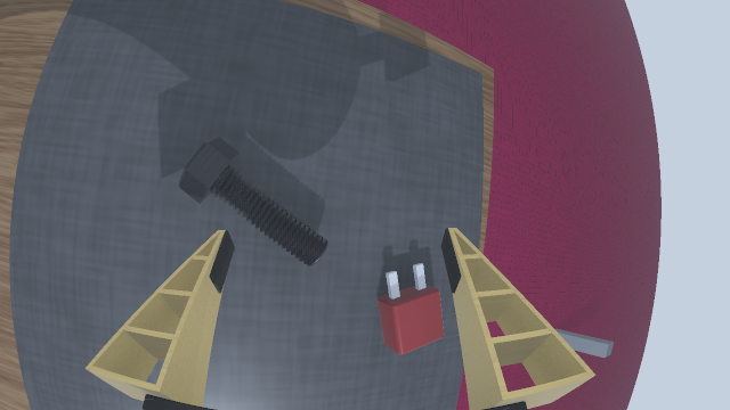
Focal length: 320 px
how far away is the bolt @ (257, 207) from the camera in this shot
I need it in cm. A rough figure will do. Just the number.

16

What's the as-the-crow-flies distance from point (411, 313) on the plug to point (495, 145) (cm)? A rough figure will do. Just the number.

130

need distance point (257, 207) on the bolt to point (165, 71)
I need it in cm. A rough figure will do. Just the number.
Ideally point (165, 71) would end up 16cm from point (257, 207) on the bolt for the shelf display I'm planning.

11

